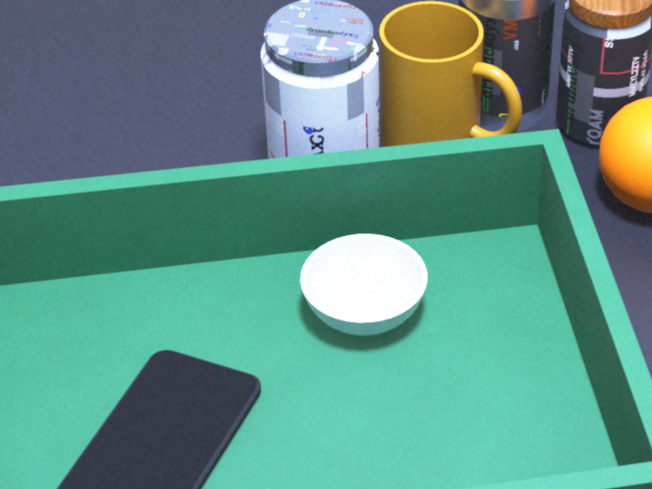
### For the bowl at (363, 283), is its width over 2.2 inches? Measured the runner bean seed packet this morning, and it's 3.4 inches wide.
yes

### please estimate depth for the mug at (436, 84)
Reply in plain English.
In camera coordinates, the mug at (436, 84) has a depth of 44.2 inches.

